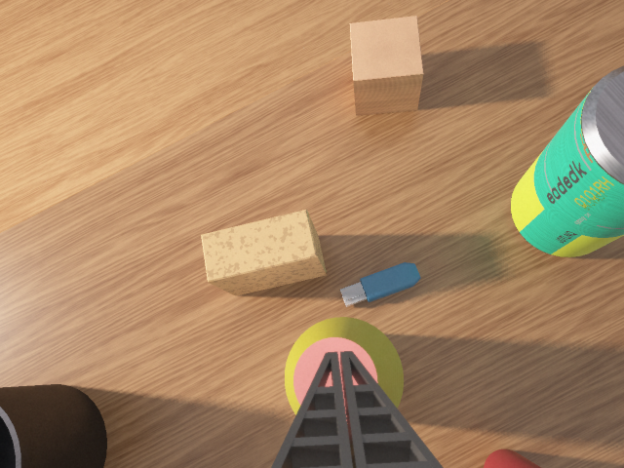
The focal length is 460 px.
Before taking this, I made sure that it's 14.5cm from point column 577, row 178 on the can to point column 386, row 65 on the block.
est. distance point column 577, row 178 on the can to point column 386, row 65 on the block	14.5cm
